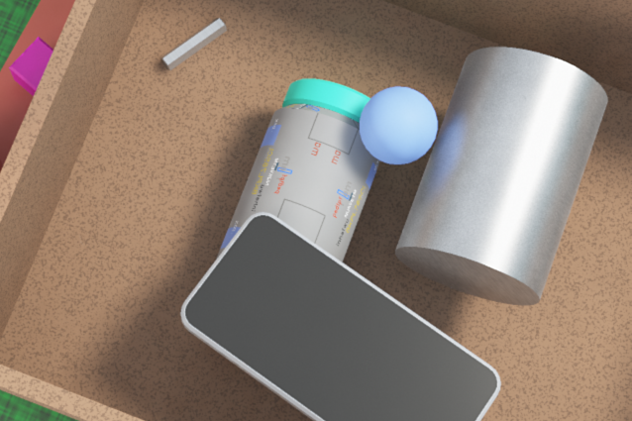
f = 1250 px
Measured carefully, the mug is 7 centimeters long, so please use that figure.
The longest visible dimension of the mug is 7 centimeters.
